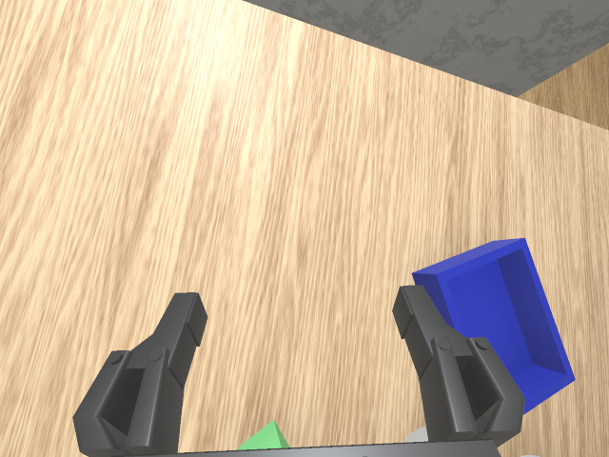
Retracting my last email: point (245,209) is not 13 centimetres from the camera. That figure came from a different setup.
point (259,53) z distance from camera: 19.4 centimetres
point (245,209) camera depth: 17.7 centimetres
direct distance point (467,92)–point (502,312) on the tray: 18.9 centimetres
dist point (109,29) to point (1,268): 15.2 centimetres
